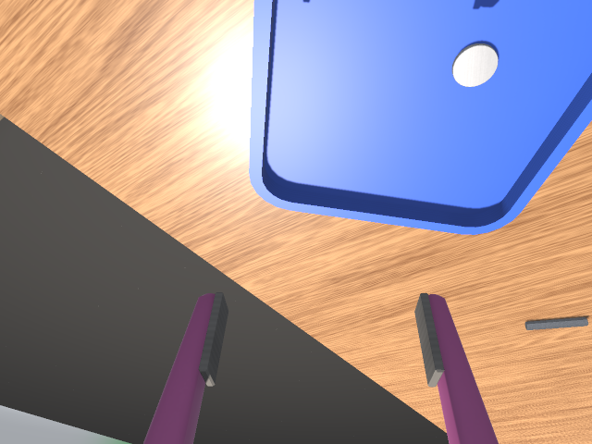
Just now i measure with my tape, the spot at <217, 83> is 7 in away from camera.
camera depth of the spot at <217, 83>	7 in
